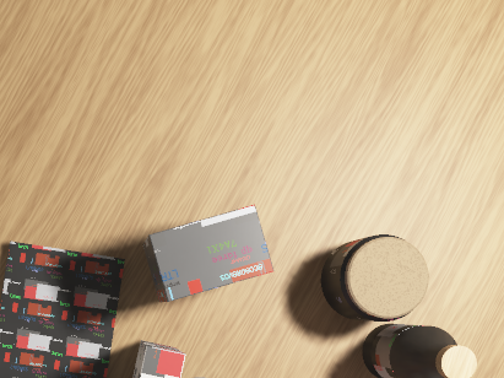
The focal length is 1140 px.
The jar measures 79 mm across.
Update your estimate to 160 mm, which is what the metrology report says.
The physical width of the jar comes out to 160 mm.
